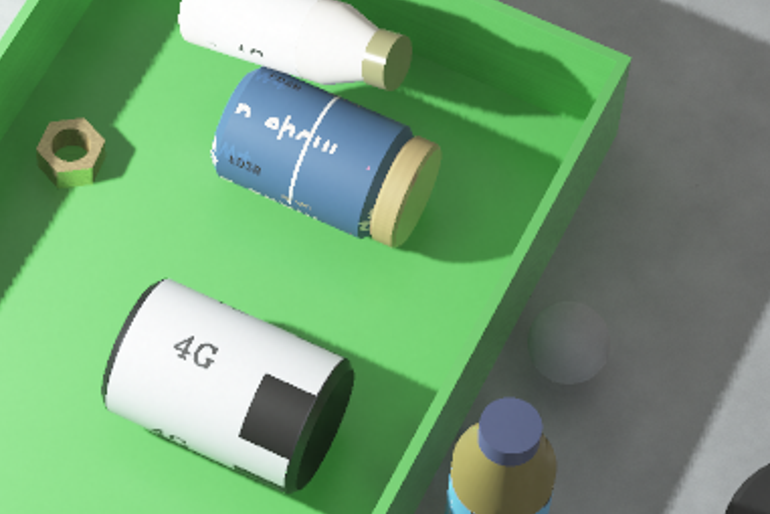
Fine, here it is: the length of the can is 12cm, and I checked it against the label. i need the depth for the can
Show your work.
Real size ~ 12.0 cm (as stated)
Edge pixels: (118, 334), (334, 434)
Apparent size = sqrt((334 - 118)**2 + (434 - 334)**2) = 238 px
Focal length ~ 3500 px
Distance from the camera = focal length * real size / apparent size = 3500 * 12.0 / 238 = 176.5 cm
